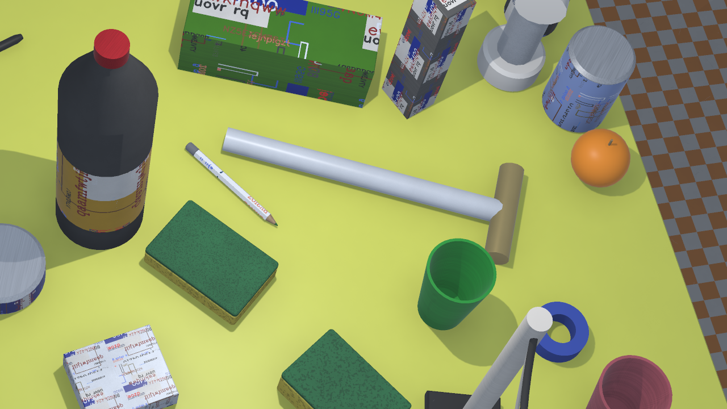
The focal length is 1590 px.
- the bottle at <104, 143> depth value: 1.4 m
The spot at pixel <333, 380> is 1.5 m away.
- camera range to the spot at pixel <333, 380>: 1.5 m
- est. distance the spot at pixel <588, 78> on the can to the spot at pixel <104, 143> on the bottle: 0.53 m
